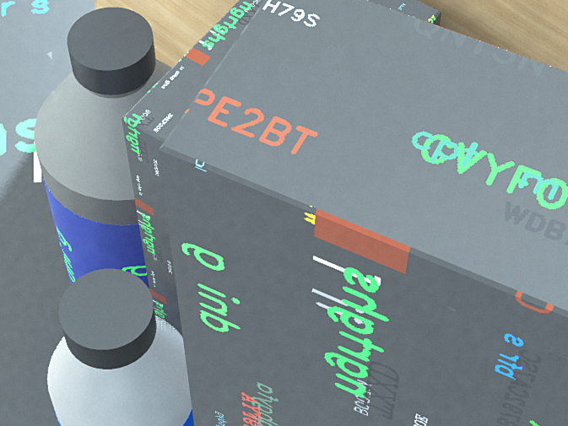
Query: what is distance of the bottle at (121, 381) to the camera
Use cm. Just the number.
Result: 40.6
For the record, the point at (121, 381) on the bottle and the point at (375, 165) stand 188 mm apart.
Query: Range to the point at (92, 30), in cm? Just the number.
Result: 44
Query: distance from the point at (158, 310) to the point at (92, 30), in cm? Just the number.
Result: 11.5
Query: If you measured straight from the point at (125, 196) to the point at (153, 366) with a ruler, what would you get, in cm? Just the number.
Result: 7.5
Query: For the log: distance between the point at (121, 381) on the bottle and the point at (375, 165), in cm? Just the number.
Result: 18.8
